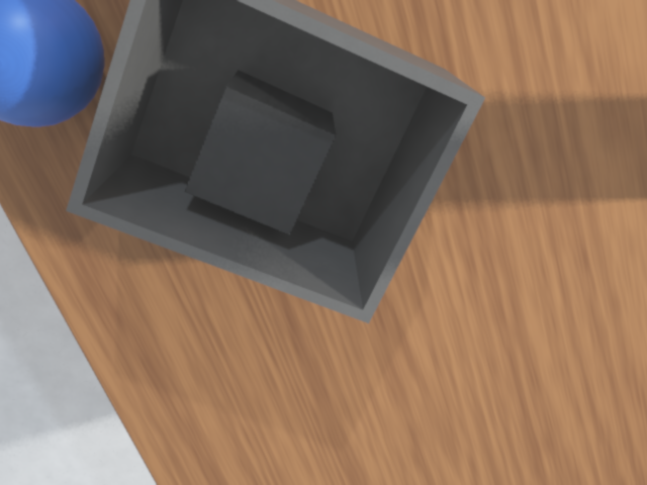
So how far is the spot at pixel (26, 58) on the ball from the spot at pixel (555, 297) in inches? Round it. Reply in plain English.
The distance is about 12 inches.
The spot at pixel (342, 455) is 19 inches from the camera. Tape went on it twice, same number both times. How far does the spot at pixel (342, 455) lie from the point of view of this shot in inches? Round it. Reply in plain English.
Using the given value, 19 inches.
